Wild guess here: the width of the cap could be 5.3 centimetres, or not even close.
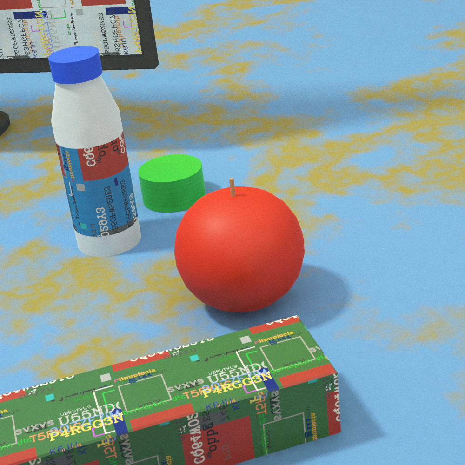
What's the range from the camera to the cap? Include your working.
True size: about 4.4 cm
Edge pixels: (141, 188), (203, 178)
Size in the image = sqrt((203 - 141)^2 + (188 - 178)^2) = 63 px
Focal length: about 910 px
Depth = focal length * true size / size in the image = 910 * 4.4 / 63 = 63.6 cm
